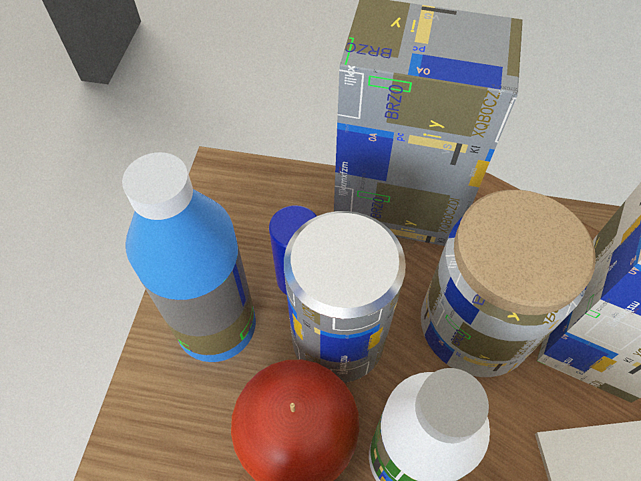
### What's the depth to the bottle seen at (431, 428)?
23.9 centimetres

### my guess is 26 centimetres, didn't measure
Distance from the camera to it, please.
23.9 centimetres

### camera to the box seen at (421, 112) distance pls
32.6 centimetres

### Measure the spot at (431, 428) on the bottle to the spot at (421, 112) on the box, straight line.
17.9 centimetres

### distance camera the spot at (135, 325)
40.9 centimetres

